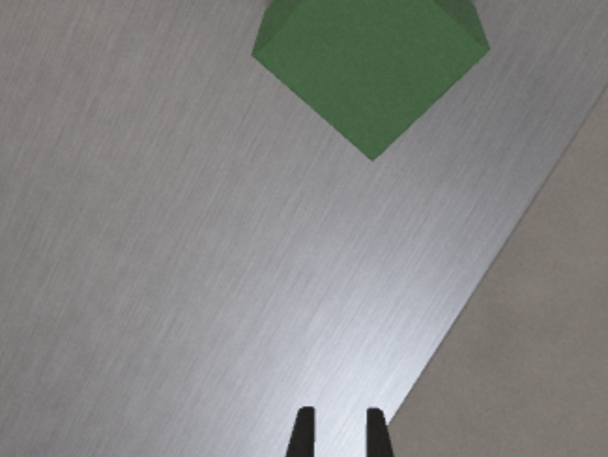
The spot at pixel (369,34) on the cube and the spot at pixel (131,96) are 103 mm apart.
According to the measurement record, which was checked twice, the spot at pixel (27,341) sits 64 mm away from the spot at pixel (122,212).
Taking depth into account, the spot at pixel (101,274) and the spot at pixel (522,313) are 911 mm apart.
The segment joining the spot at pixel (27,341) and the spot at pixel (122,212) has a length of 64 mm.
